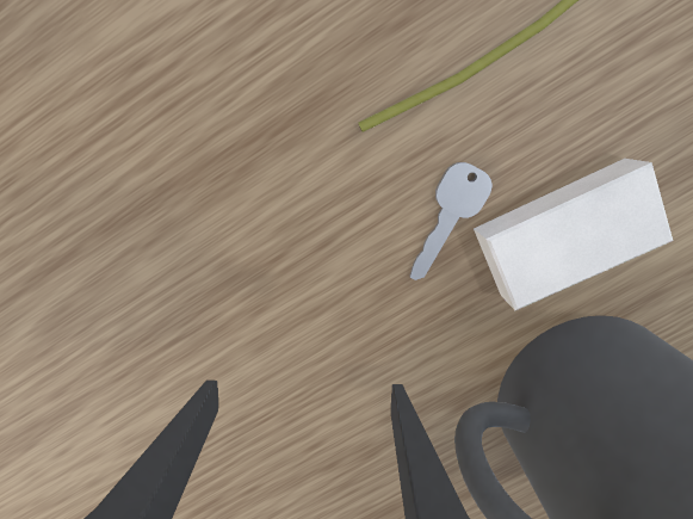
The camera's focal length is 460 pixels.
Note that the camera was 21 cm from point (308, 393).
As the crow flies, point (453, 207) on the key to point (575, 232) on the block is 5 cm.
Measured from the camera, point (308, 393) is 21 cm away.
